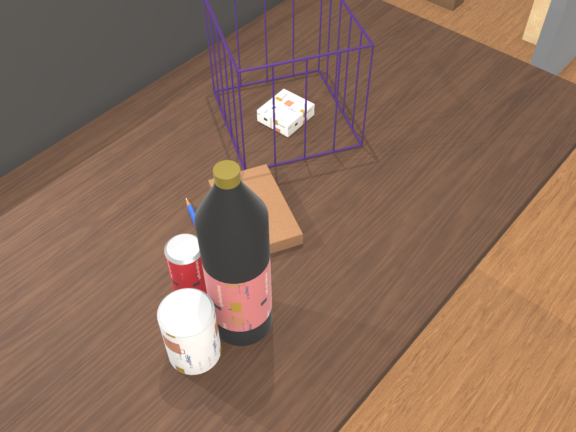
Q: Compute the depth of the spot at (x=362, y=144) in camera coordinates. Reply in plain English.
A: Looks like 117.5 cm.
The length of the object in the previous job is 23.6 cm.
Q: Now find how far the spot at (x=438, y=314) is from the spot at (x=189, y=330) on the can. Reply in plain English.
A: My estimate is 137 cm.
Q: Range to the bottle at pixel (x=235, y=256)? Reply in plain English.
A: The camera is 75.4 cm from the bottle at pixel (x=235, y=256).
